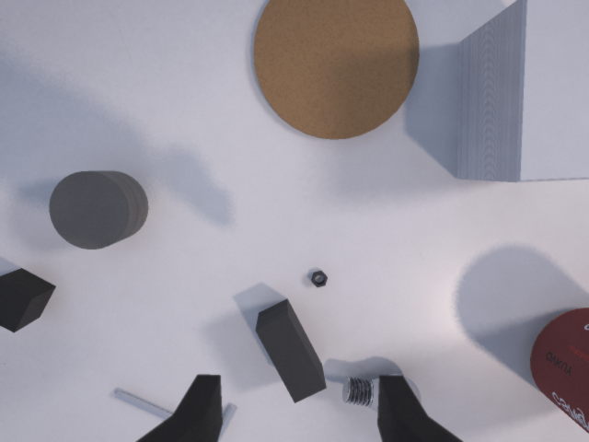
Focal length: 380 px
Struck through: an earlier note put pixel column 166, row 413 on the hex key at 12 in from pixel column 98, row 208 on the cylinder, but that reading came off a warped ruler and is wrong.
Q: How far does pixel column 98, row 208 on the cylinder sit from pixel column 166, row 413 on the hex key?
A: around 6 in
